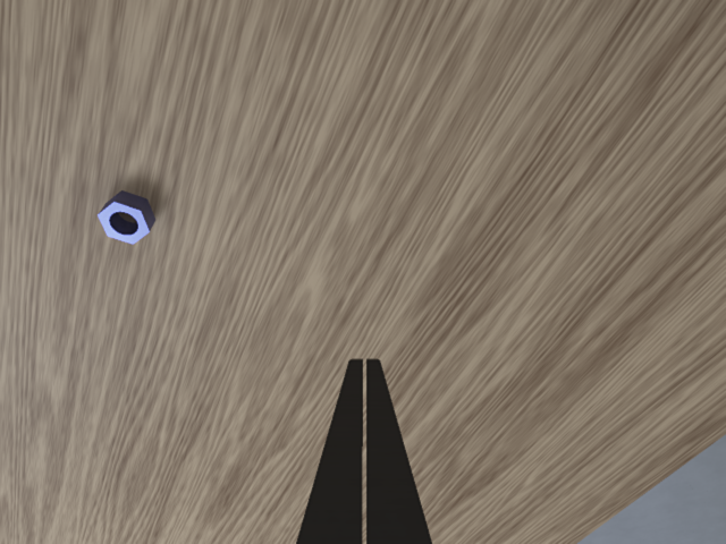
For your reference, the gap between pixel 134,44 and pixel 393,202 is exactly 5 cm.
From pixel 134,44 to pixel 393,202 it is 5 cm.
